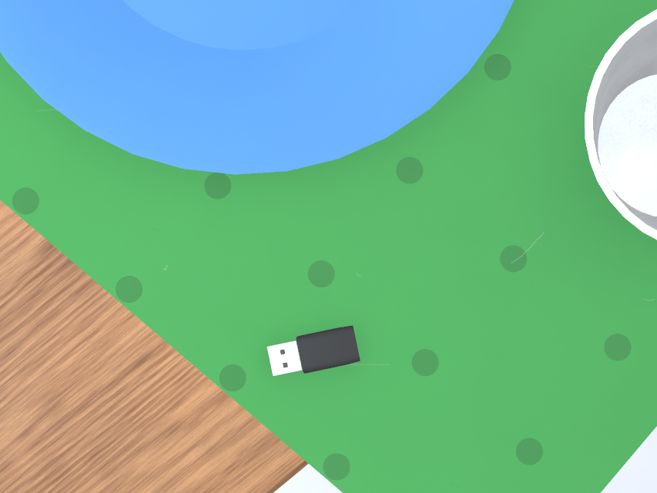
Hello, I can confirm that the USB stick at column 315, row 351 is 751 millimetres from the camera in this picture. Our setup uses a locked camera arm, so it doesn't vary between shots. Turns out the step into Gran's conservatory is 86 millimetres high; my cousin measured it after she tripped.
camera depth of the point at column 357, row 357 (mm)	751
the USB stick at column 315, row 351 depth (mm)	751
